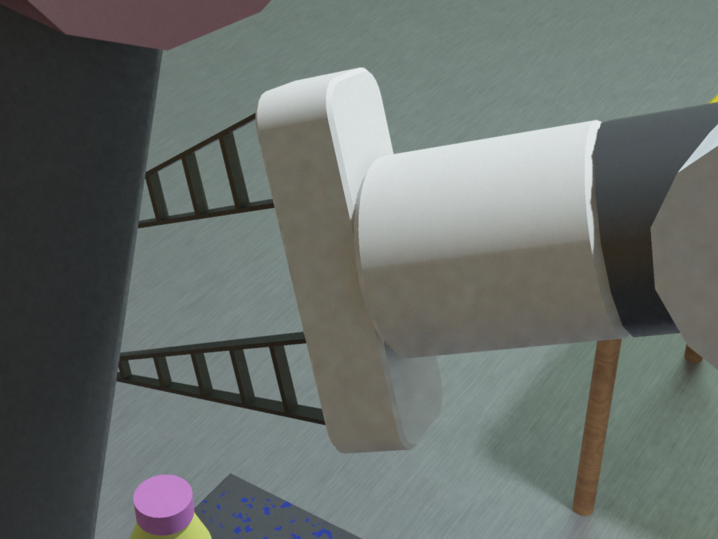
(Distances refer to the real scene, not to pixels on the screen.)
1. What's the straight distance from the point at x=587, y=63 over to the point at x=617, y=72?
7.4 cm
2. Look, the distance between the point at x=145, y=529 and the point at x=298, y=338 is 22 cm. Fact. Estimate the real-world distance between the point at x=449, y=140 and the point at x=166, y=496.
186.3 cm
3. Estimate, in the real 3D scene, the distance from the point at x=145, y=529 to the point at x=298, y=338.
22 cm
